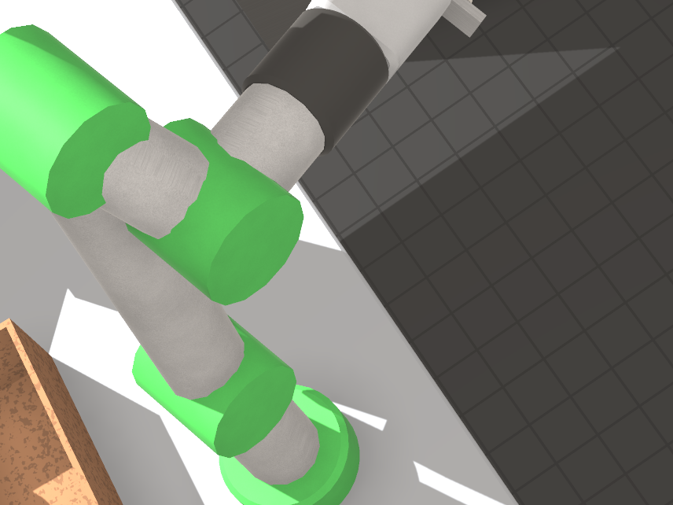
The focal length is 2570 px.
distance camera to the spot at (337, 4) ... 1.36 m.
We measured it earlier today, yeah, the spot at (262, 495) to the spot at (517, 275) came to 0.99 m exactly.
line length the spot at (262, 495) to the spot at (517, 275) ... 0.99 m.
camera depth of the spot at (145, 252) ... 1.36 m.
